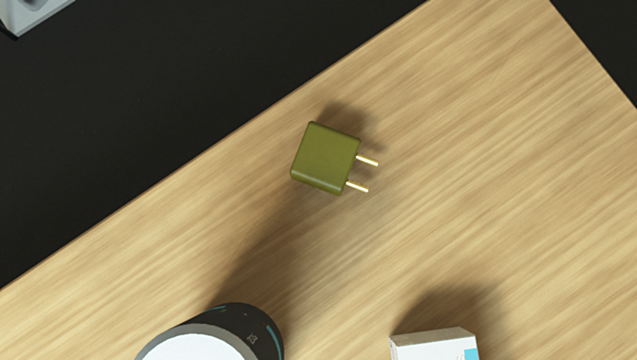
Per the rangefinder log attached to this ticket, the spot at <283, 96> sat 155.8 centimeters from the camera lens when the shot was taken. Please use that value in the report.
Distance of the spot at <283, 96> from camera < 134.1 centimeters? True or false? False.
